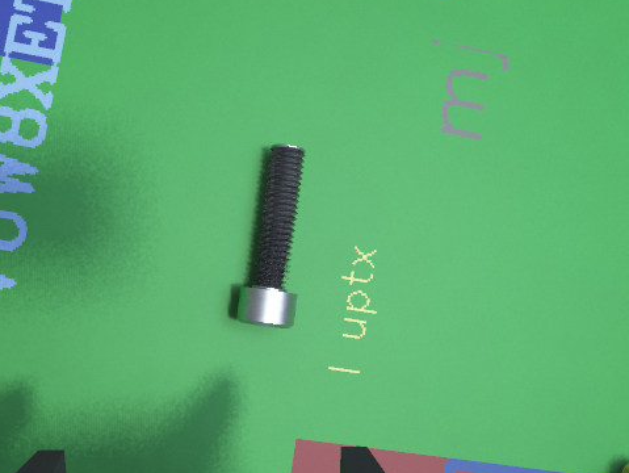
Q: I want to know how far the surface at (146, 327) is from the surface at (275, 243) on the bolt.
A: Around 0.033 meters, point to point.
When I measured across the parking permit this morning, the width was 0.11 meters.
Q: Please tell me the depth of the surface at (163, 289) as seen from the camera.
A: About 0.159 meters.
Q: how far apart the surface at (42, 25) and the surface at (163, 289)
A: It's about 0.063 meters.
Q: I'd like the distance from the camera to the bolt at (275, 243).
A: It's about 0.156 meters away.
